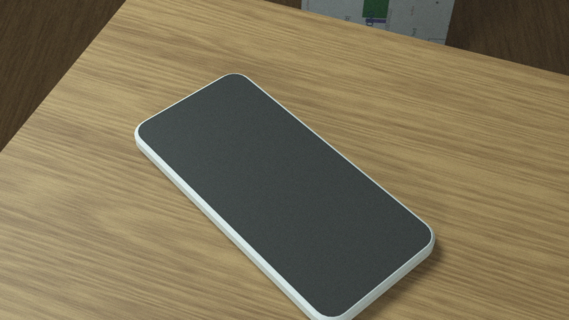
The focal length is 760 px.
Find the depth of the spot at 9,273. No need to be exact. Roughly 34 centimeters
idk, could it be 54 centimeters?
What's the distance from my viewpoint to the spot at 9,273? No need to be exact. Roughly 34 centimeters
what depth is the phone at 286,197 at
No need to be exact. Roughly 36 centimeters
